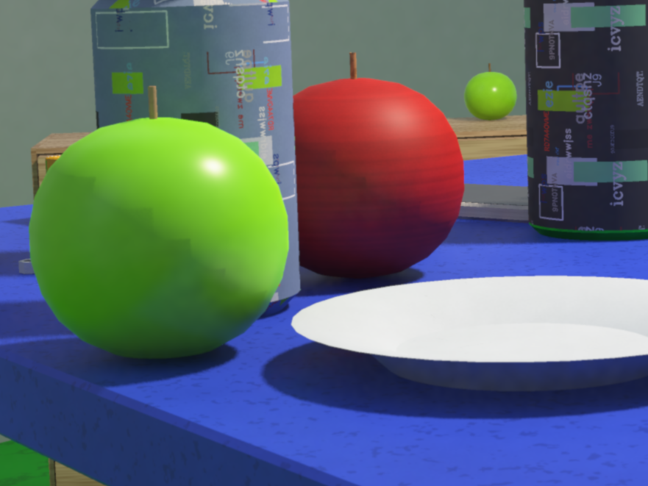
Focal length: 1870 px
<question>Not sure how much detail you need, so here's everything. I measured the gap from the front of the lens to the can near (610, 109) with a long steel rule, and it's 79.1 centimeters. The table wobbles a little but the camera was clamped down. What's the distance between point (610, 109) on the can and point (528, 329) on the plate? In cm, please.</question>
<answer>22.5 centimeters</answer>
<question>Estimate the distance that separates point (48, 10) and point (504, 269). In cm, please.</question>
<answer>299.9 centimeters</answer>
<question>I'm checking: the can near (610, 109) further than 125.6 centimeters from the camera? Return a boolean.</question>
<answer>False</answer>
